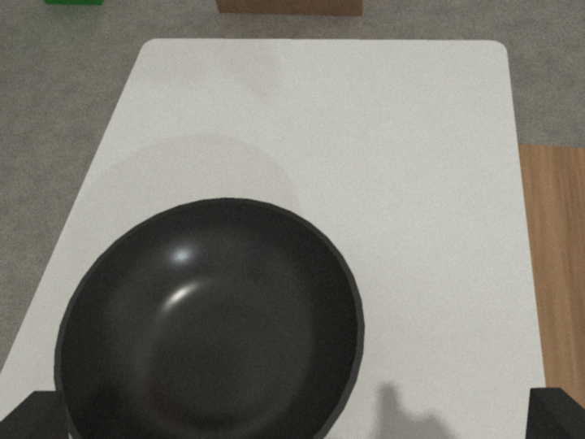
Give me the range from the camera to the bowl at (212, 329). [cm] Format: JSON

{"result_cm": 26.2}

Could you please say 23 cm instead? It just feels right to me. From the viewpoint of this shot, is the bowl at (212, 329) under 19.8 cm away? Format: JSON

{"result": false}

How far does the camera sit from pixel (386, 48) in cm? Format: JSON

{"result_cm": 36.8}

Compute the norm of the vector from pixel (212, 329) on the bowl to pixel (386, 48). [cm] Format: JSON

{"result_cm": 23.1}

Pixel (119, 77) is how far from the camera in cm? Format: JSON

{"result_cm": 174.3}

